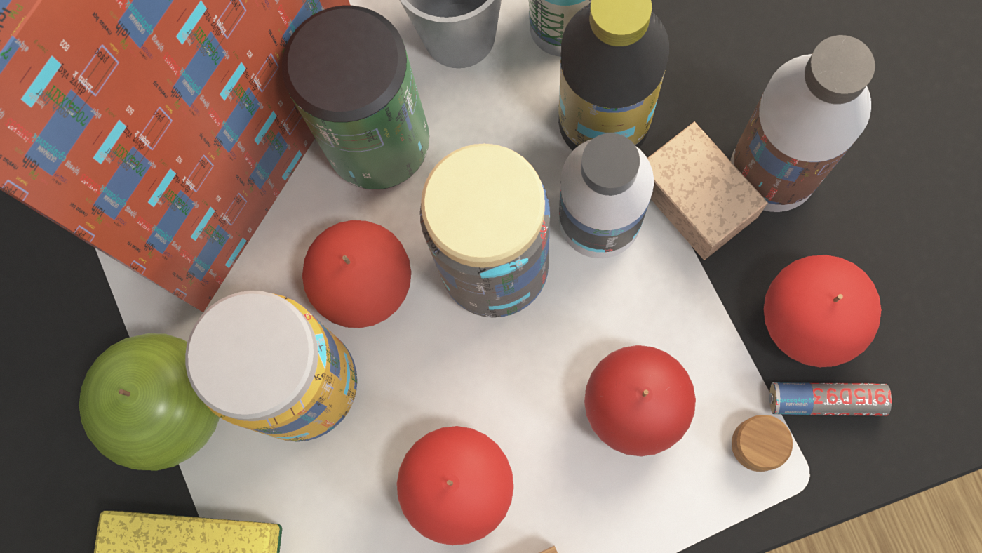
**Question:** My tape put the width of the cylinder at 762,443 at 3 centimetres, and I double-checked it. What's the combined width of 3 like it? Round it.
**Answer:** 9 centimetres

